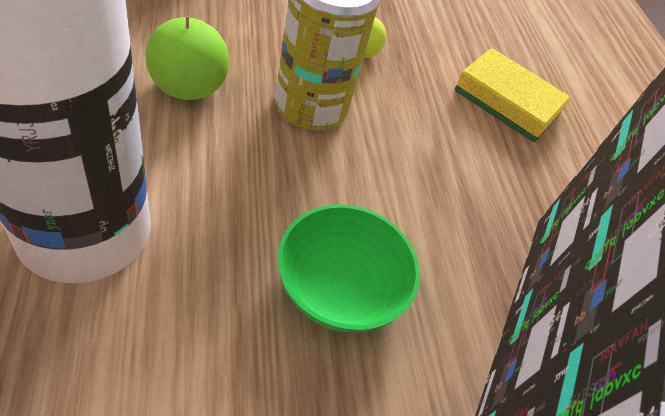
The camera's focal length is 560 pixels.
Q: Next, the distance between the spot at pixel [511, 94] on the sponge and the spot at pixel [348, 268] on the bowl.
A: 251 millimeters
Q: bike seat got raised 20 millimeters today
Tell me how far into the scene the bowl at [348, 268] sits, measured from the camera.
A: 404 millimeters
